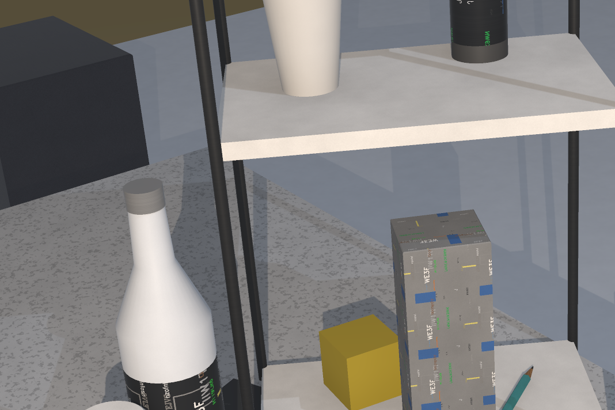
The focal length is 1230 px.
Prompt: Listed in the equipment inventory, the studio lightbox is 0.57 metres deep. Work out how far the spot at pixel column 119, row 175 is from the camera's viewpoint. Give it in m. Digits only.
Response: 1.751

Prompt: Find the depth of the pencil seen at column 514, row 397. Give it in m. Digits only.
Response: 1.116

